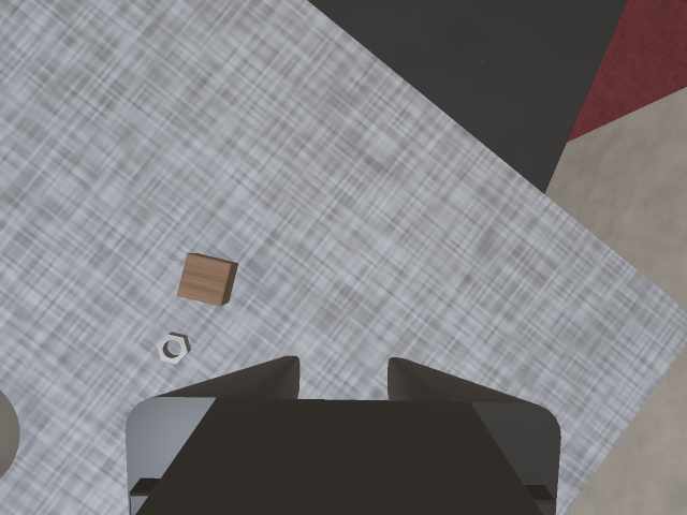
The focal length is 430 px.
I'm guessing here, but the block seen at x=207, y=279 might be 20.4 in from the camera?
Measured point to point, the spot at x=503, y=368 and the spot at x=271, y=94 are 9 in apart.
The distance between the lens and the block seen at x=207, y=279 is 9.6 in.
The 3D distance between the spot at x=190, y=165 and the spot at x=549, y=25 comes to 9.9 in.
